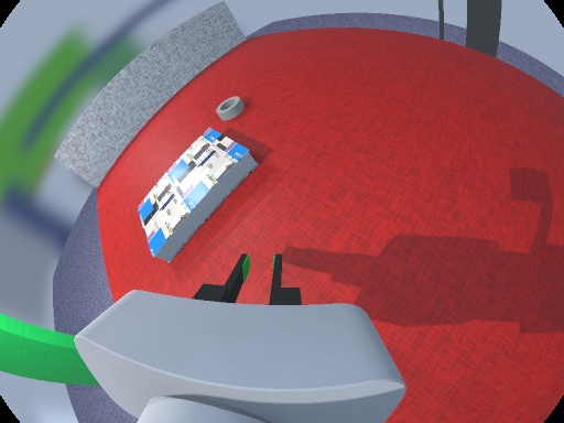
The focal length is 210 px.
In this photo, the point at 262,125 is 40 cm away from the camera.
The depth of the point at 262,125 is 40 cm.
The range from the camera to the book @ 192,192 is 32.5 cm.
